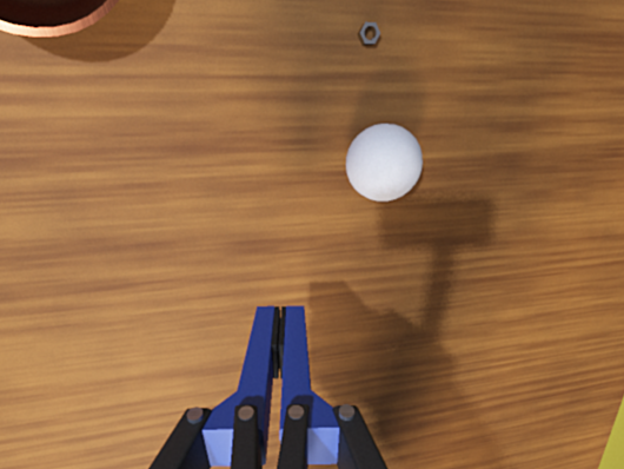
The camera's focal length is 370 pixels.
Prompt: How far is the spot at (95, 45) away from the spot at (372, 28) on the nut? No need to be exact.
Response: around 14 centimeters

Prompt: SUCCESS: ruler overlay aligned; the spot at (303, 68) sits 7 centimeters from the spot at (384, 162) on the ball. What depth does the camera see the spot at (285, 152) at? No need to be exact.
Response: around 22 centimeters

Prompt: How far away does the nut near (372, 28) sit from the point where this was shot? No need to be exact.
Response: around 21 centimeters

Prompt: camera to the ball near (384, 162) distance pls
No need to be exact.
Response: around 19 centimeters

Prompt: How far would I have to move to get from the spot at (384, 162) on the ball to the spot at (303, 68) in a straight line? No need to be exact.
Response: 7 centimeters

